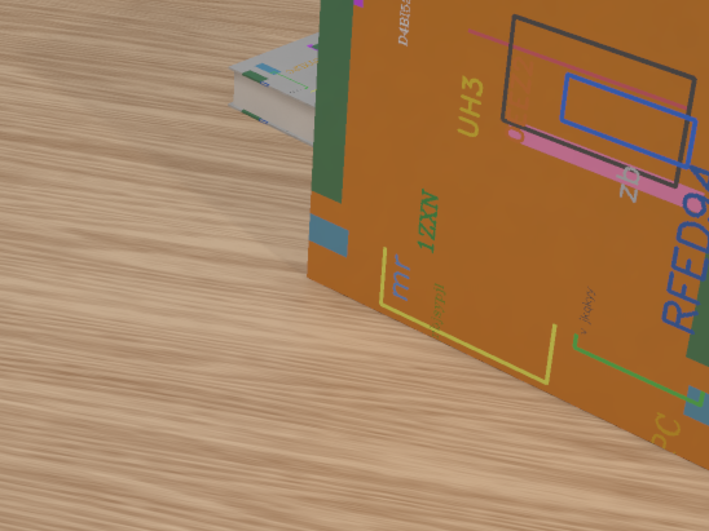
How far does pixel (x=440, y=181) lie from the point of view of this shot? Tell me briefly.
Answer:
It's 57.4 centimetres away.
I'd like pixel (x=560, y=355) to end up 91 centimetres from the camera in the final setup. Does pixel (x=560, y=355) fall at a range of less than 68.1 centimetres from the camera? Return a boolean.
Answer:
true
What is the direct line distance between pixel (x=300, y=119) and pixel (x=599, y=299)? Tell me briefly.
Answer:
I'd say 21 centimetres.
